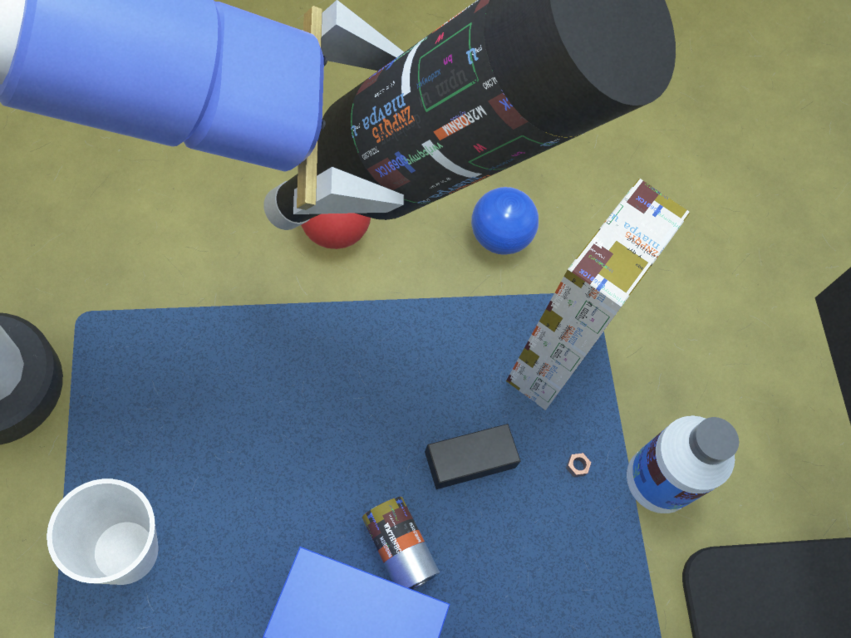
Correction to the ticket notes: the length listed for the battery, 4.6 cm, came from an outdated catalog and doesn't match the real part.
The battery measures 3.2 cm across.
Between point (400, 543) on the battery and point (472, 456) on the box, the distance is 8.7 cm.
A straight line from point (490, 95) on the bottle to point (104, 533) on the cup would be 43.9 cm long.
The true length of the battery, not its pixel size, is 6.3 cm.
